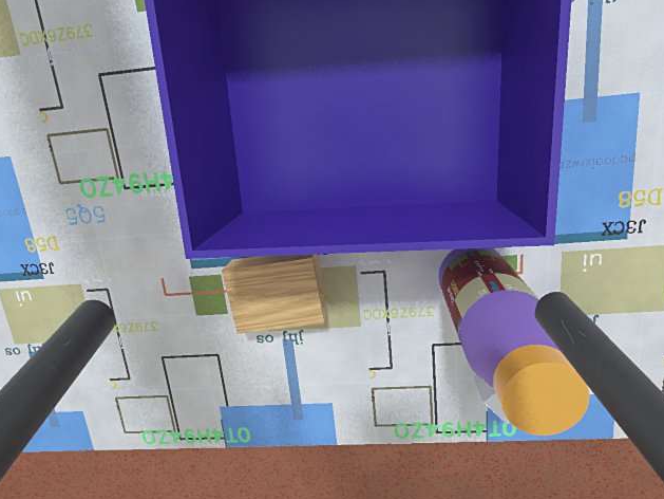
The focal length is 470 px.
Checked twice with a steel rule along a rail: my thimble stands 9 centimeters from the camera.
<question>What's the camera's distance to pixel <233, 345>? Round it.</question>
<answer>About 32 centimeters.</answer>
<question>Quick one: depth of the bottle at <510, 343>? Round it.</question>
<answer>About 18 centimeters.</answer>
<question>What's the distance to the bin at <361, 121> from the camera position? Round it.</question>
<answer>About 27 centimeters.</answer>
